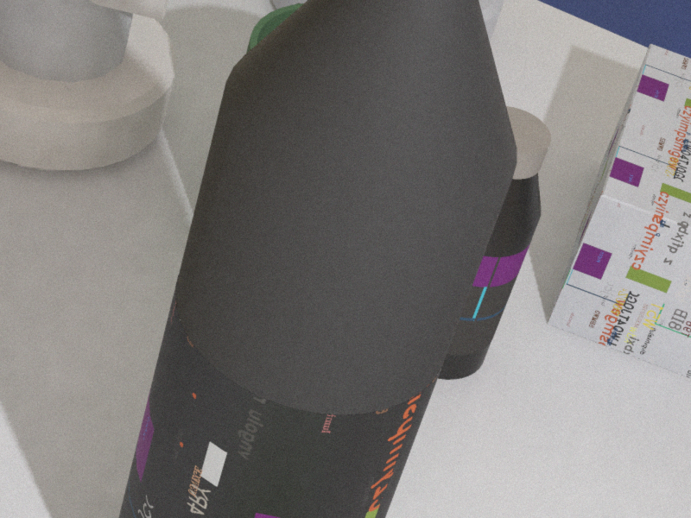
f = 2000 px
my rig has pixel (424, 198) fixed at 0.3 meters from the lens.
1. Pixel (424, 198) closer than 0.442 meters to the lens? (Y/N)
Y
